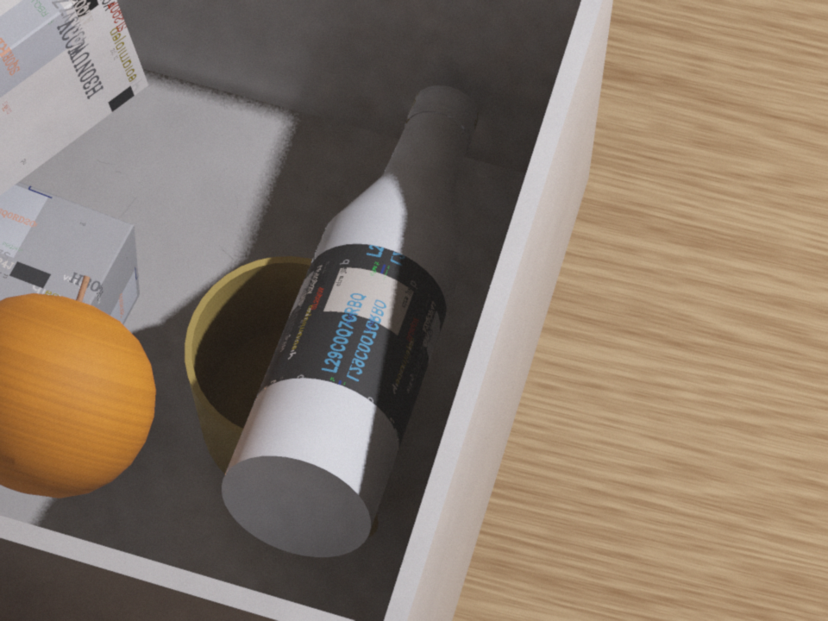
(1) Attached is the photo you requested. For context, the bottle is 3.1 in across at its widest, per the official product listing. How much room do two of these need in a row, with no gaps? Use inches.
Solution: 6.2
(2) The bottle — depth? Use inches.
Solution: 51.7
